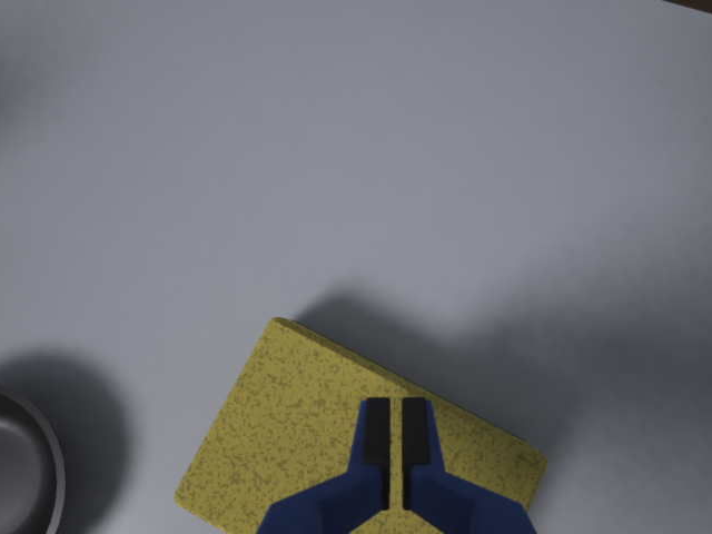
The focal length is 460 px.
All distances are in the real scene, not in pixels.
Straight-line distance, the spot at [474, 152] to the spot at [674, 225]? About 9.2 cm.
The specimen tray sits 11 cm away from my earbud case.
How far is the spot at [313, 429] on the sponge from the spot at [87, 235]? About 13.2 cm.
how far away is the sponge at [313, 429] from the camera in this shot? About 16 cm.
